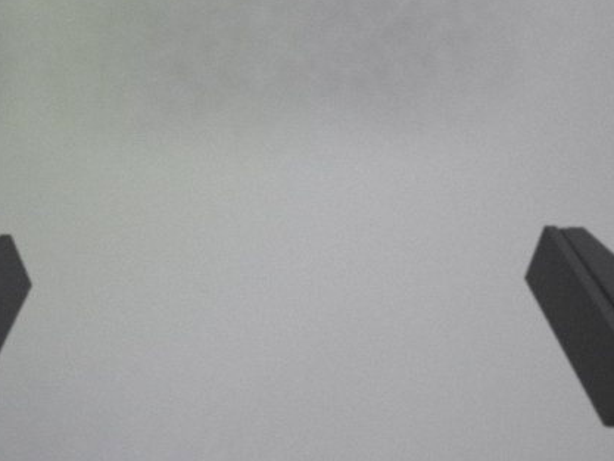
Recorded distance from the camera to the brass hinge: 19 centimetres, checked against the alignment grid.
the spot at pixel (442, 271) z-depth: 15.6 centimetres
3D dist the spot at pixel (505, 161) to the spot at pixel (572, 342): 5.7 centimetres
